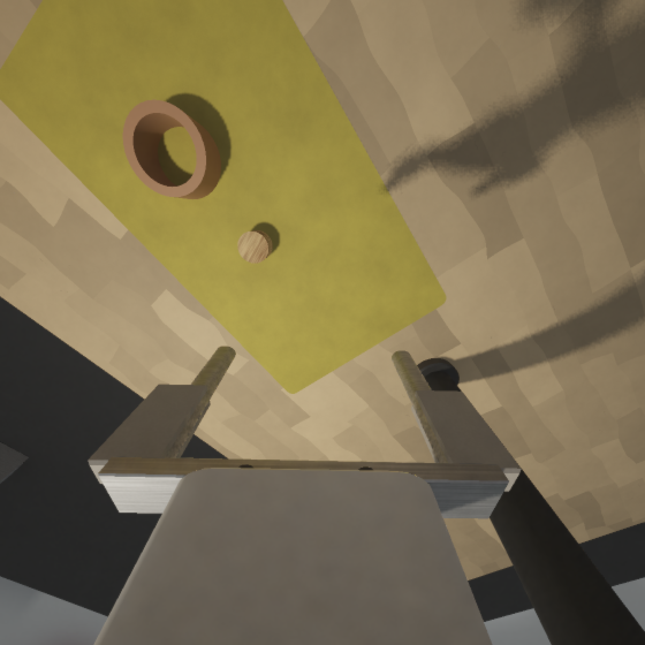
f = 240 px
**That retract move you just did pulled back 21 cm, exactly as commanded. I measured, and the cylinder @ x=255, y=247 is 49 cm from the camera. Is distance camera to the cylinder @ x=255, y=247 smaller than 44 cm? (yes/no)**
no

